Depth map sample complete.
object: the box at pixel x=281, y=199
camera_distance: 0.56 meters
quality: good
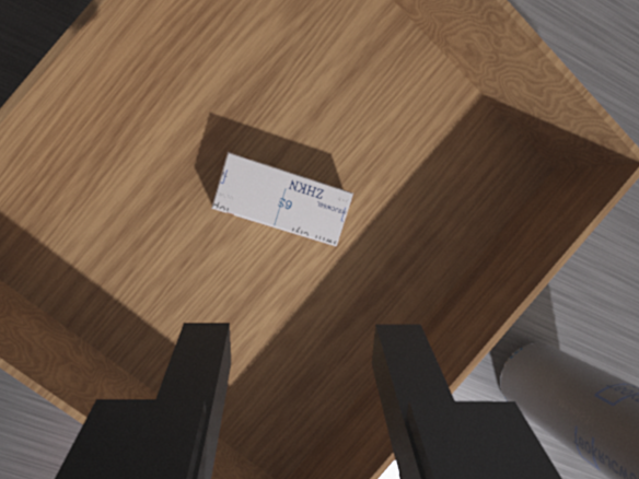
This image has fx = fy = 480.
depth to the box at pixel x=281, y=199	0.56 meters.
